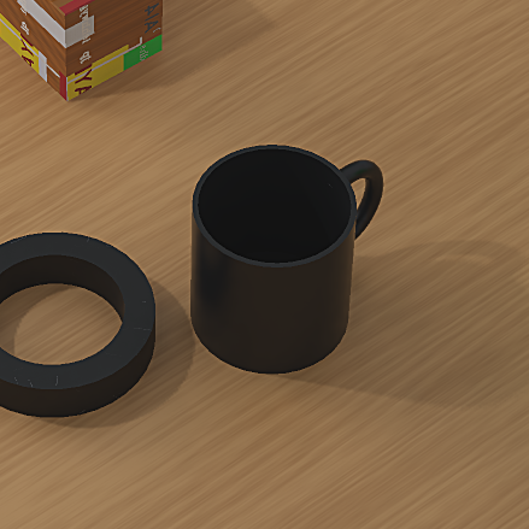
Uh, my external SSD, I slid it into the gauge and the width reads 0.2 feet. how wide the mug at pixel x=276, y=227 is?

approximately 0.3 feet

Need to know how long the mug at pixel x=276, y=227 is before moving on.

approximately 0.4 feet

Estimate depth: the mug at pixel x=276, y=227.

approximately 5.5 feet

